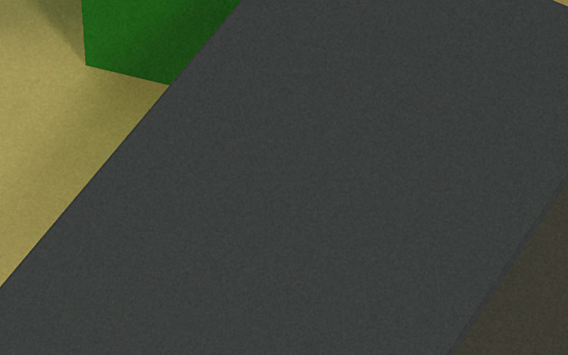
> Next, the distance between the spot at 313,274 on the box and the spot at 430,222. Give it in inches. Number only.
1
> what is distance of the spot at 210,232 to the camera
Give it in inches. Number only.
15
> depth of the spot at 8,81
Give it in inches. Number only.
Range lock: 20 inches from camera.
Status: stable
20
